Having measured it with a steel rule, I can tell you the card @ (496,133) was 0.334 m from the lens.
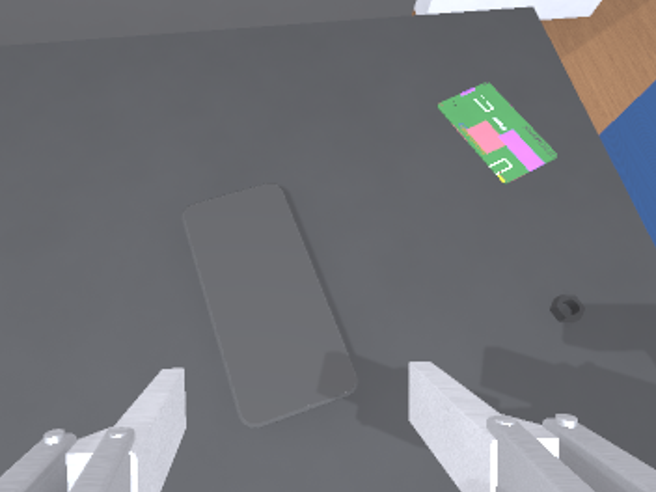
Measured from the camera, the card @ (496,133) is 0.334 m away.
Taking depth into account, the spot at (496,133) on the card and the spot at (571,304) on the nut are 0.128 m apart.
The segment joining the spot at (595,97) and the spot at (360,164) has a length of 1.313 m.
